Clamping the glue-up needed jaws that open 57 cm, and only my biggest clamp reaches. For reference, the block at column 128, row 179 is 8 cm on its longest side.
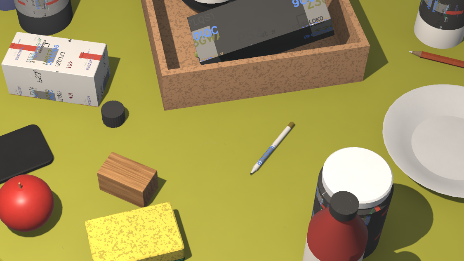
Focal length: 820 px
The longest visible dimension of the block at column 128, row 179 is 8 cm.
